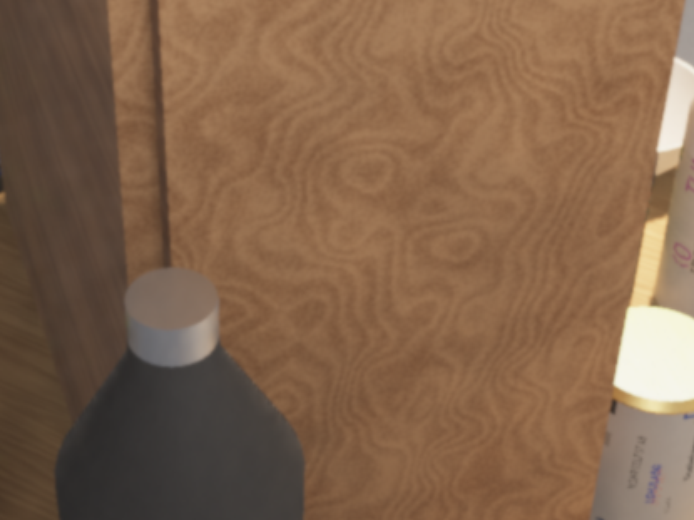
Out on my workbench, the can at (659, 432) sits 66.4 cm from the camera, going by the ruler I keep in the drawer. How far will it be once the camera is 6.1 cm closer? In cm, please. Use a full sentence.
That comes to 60.3 cm.
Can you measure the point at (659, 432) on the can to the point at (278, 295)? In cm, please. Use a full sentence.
A string stretched from the point at (659, 432) on the can to the point at (278, 295) would measure 22.3 cm.
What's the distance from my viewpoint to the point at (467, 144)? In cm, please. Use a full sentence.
The z-distance from the camera to the point at (467, 144) is 50 cm.
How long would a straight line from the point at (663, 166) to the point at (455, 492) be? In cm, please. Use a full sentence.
Measured point to point, the point at (663, 166) and the point at (455, 492) are 34.5 cm apart.
